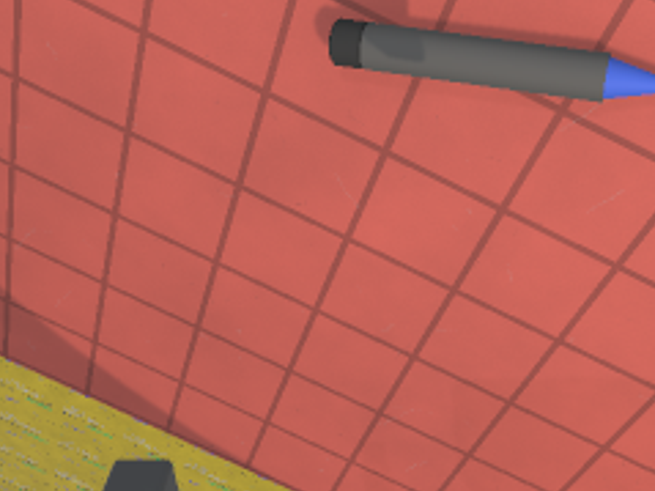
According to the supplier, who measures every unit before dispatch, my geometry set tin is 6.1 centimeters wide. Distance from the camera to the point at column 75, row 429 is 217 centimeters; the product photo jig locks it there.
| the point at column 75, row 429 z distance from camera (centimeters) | 217 |
